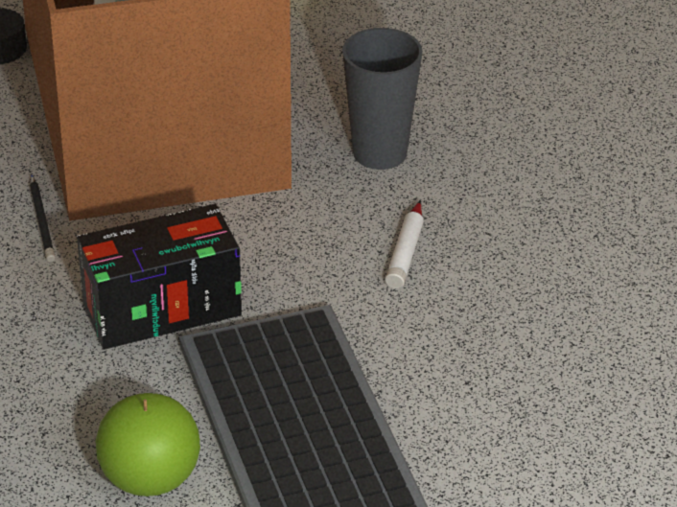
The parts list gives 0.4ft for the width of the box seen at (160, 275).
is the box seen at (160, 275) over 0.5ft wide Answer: no
